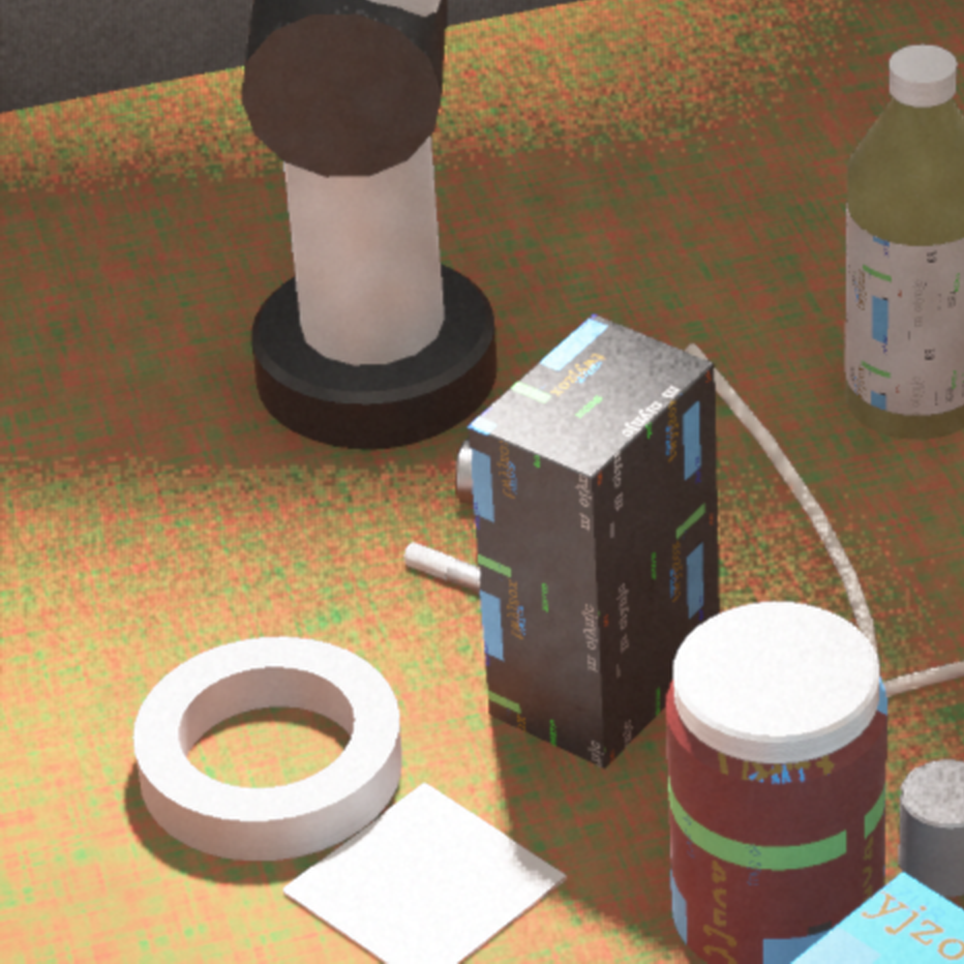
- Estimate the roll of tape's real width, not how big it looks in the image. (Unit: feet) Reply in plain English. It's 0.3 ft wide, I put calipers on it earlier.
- Based on your figure, 0.3 ft.
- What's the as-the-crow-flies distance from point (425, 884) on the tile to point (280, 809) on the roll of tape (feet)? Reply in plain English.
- I get 0.2 ft.
